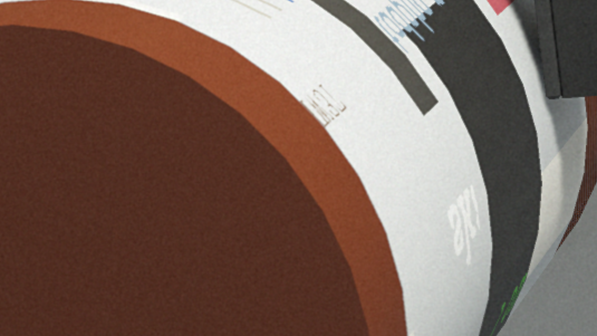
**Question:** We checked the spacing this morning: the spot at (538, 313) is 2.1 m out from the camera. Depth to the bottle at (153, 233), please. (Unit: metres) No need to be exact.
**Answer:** 0.33 m

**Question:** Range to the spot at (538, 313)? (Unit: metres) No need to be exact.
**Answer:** 2.1 m

